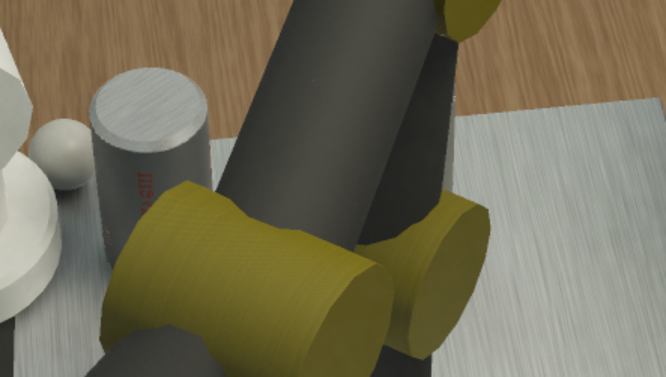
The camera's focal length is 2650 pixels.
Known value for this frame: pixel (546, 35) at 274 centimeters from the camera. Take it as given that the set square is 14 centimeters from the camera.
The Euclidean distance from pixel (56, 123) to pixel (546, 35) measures 123 centimeters.
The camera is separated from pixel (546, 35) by 274 centimeters.
